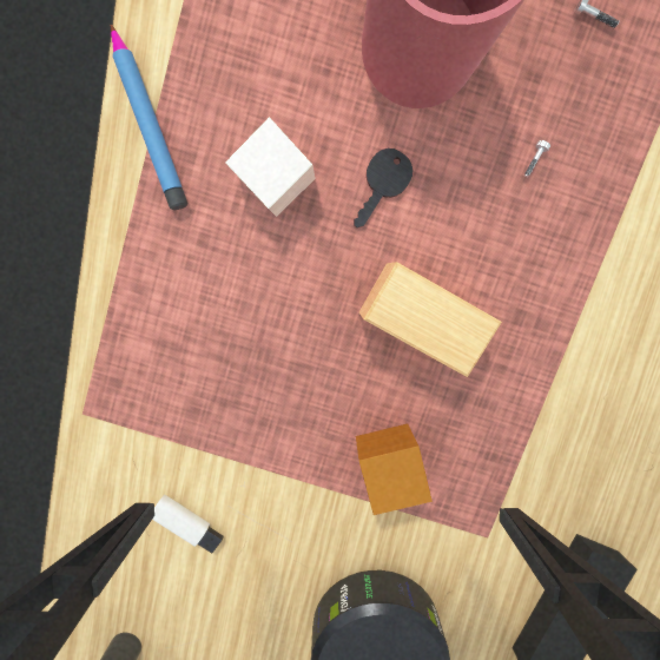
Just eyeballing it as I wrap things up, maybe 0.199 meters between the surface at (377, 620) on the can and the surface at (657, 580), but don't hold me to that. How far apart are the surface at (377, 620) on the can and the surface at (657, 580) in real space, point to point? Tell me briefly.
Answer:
Around 0.194 meters.
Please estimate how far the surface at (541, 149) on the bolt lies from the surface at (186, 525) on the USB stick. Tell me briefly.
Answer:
Roughly 0.309 meters in a straight line.
